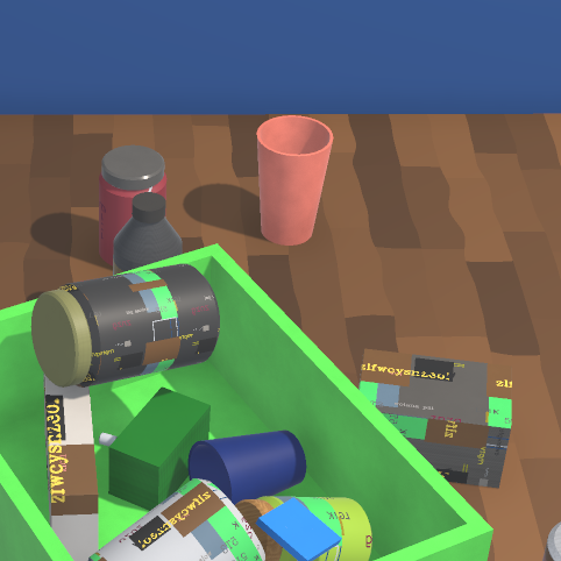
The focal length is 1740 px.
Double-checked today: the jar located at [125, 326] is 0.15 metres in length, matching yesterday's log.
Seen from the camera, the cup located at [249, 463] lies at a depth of 1.37 metres.
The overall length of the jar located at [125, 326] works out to 0.15 metres.
